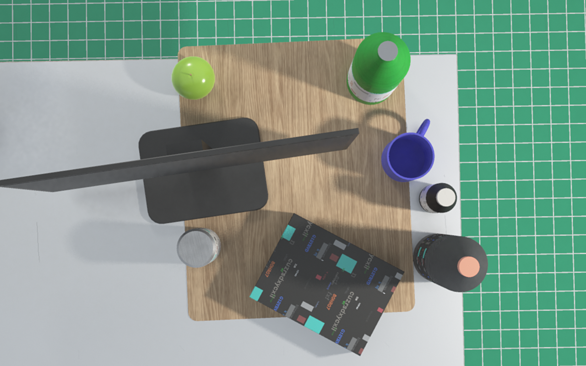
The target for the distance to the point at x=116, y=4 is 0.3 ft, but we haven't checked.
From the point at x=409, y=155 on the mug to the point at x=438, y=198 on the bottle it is 0.5 ft.
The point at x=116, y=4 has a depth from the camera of 8.1 ft.
